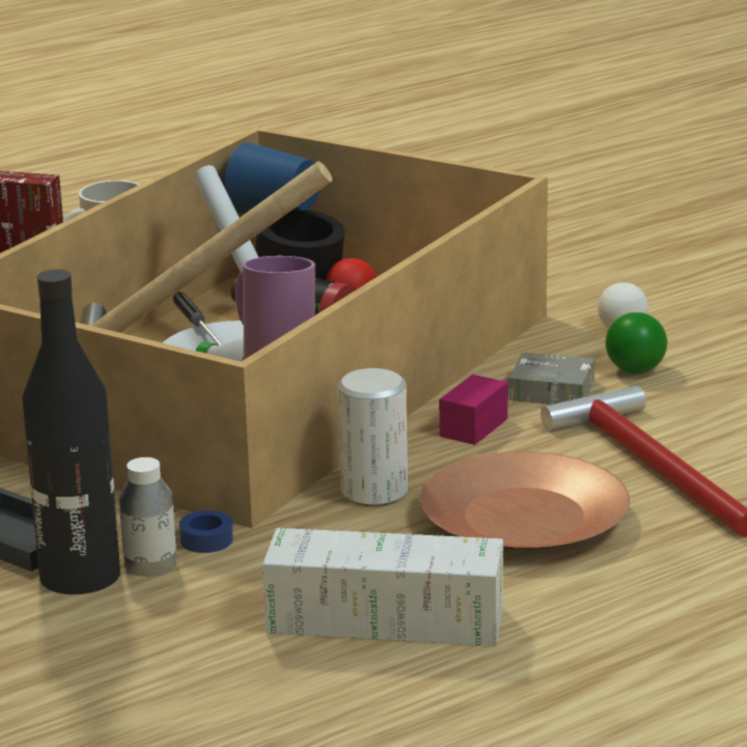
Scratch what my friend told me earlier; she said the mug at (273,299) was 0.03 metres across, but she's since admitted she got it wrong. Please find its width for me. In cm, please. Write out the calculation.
Distance from the camera: about 230.3 cm
Endpoints: (237, 308), (313, 308)
Apparent size = 313 - 237 = 76 px
Focal length: about 2290 px
True size = distance from the camera * apparent size / focal length = 230.3 * 76 / 2290 = 7.6 cm
